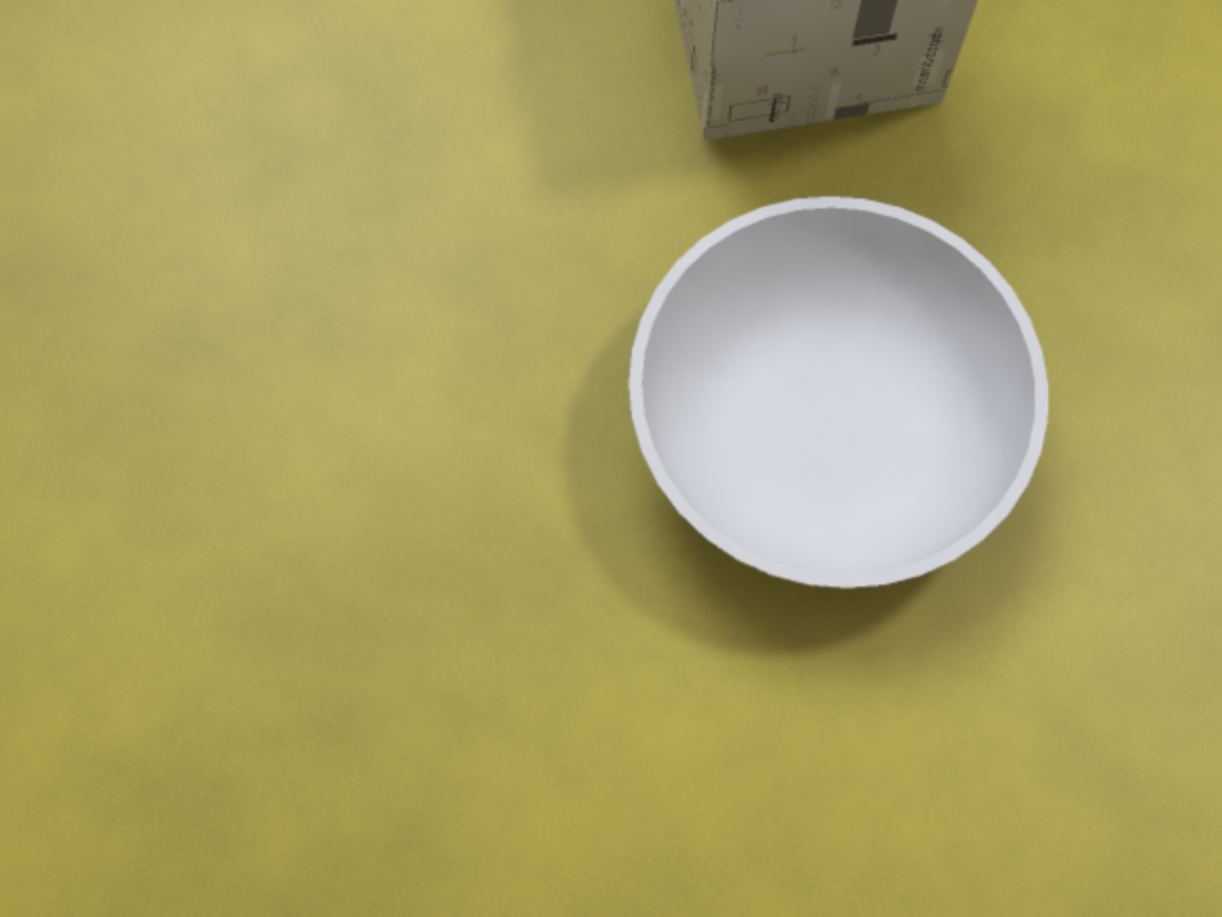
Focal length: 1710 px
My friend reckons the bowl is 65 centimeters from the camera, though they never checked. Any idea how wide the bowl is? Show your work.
Distance ~ 40.4 cm
Endpoints: (631, 392), (1047, 392)
Apparent span = 1047 - 631 = 416 px
Physical span = distance * apparent span / focal length = 40.4 * 416 / 1710 = 9.8 cm
